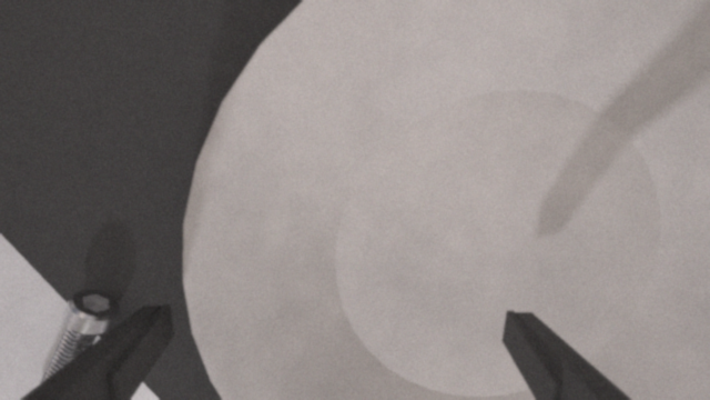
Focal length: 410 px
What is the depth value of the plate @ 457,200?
approx. 11 centimetres
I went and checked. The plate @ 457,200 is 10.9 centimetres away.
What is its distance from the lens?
10.9 centimetres
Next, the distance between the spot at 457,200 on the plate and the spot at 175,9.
approx. 8.4 centimetres
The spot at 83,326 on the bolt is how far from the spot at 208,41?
approx. 7.8 centimetres
